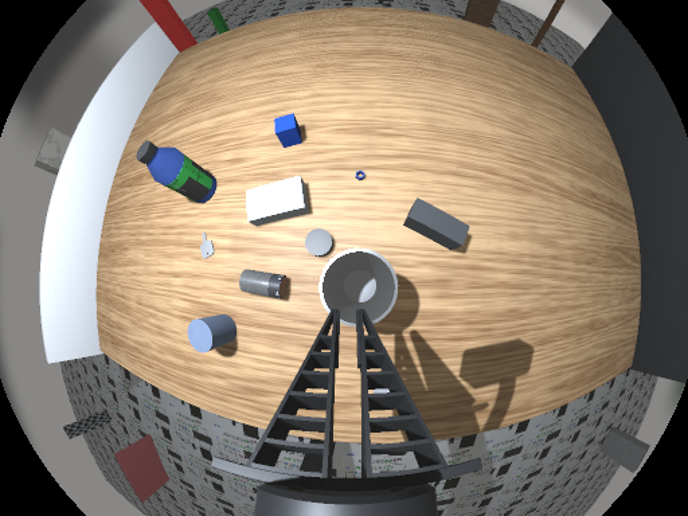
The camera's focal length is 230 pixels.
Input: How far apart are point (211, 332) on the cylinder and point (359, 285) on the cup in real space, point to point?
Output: 21 cm
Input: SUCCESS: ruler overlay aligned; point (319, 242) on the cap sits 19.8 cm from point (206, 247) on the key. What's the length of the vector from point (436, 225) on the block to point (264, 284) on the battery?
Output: 23.3 cm
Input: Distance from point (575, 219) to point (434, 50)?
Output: 49.5 cm
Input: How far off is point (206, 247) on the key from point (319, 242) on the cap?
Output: 19.8 cm
